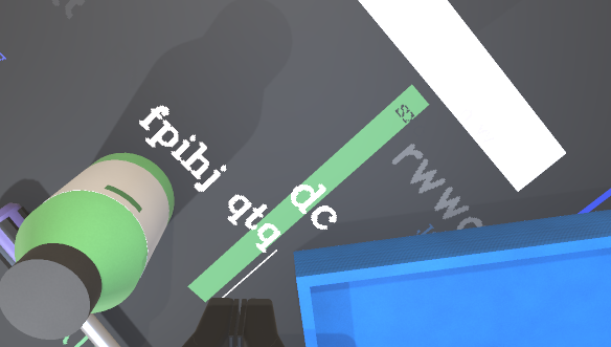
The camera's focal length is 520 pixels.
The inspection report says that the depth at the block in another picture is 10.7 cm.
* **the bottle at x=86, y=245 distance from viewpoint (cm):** 17.8
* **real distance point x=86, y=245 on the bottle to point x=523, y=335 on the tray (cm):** 24.7
